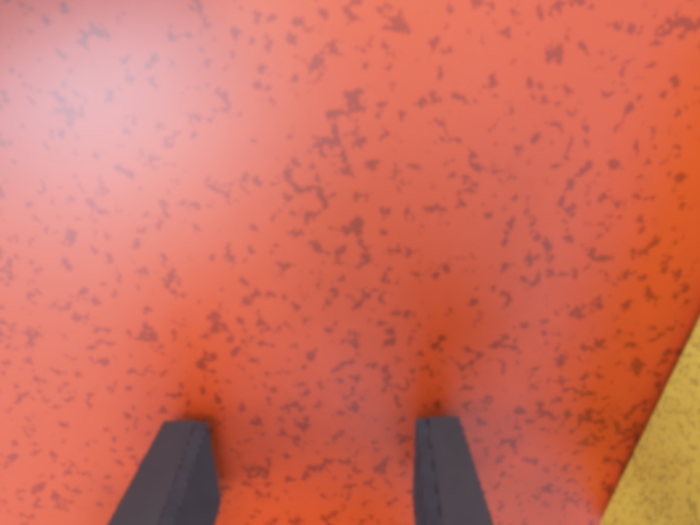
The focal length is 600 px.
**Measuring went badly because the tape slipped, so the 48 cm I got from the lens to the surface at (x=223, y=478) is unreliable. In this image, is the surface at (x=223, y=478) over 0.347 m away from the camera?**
no

